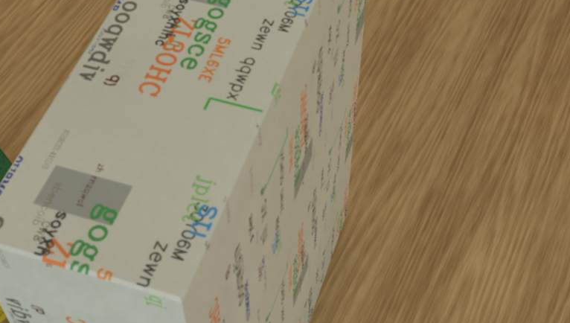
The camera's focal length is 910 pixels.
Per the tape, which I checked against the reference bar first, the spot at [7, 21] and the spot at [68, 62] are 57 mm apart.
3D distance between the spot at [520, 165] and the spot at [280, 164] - 267 mm
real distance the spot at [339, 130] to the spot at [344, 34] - 61 mm
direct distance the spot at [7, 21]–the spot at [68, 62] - 57 mm
